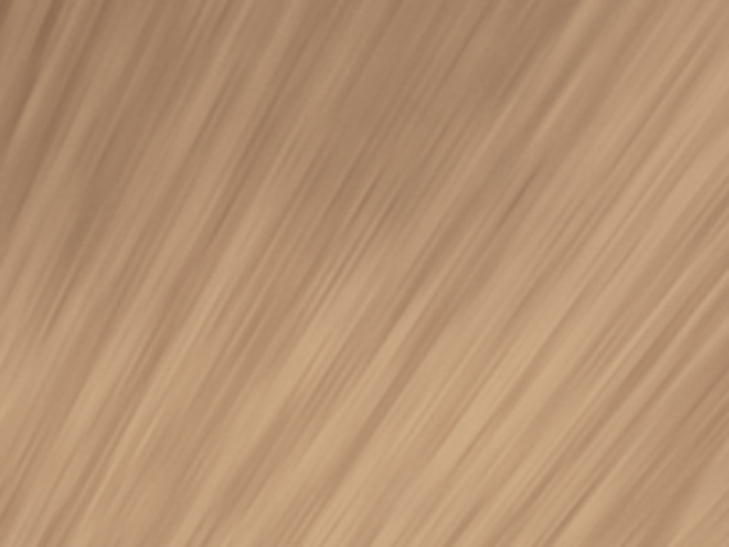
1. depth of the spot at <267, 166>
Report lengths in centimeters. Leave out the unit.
21.6
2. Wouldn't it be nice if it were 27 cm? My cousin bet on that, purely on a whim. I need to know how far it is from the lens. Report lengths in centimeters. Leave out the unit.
21.6
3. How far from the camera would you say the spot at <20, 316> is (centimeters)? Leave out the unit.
22.3
